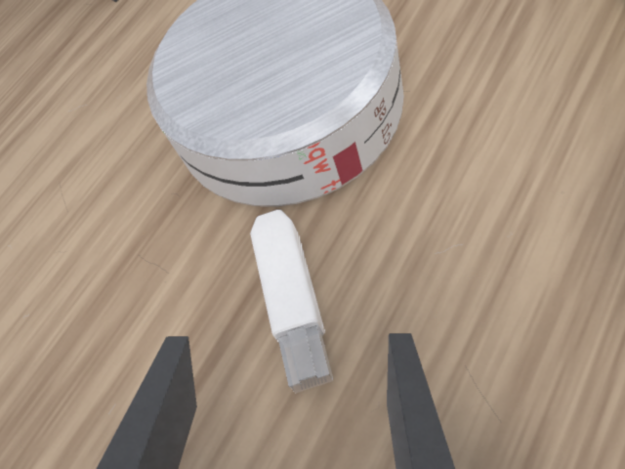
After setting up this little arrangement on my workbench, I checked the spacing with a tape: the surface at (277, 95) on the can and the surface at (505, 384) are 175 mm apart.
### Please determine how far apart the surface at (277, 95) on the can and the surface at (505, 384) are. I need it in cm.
17.5cm

